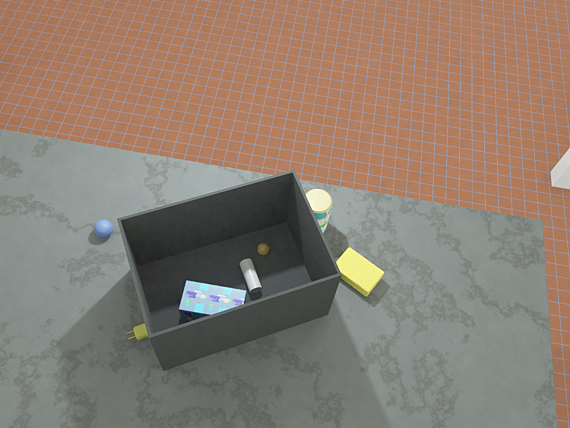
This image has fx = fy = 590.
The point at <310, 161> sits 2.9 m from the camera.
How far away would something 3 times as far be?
8.7 m
